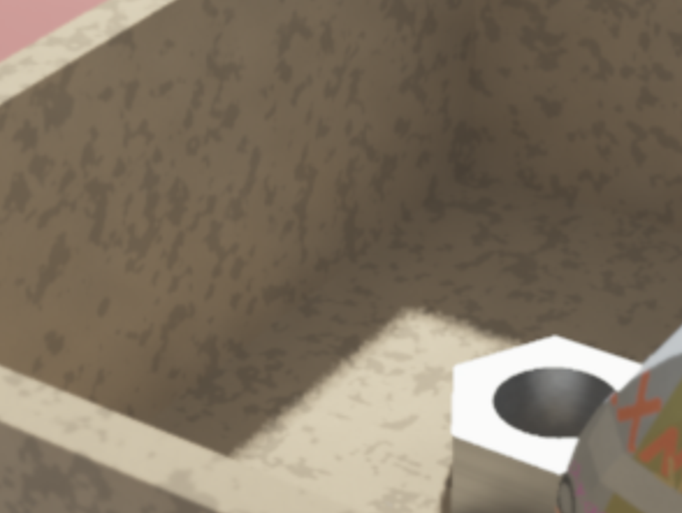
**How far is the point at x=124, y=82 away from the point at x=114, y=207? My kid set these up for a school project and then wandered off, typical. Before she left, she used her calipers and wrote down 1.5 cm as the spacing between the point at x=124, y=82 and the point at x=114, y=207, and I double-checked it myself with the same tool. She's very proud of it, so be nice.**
1.5 cm

